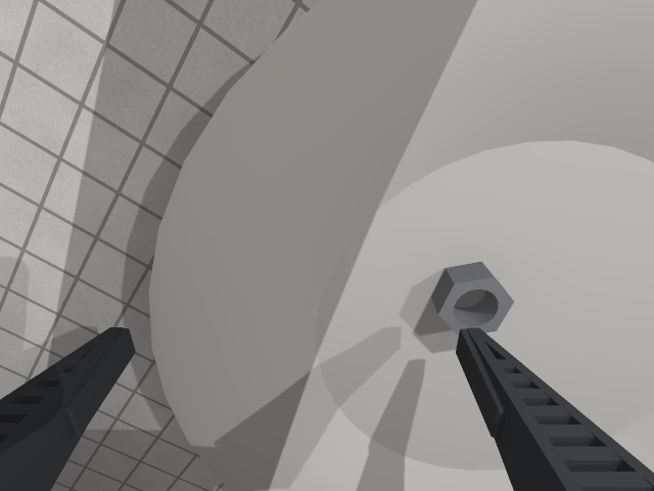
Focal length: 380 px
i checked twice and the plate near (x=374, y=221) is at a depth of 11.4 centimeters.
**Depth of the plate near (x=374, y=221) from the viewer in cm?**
11.4

